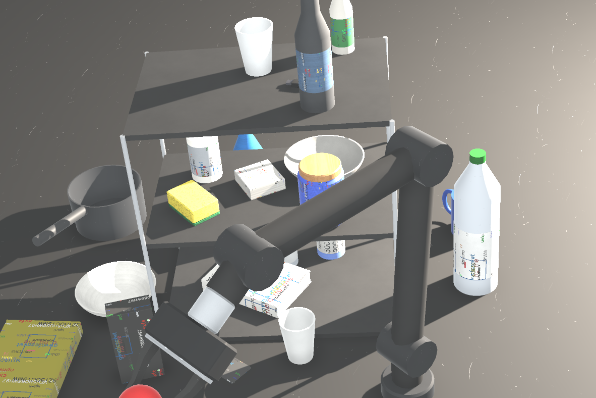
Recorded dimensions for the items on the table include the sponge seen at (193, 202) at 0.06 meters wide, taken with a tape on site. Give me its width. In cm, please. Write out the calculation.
True span ≈ 6.0 cm (your figure)
There's nothing to calculate: the width is 6.0 cm.
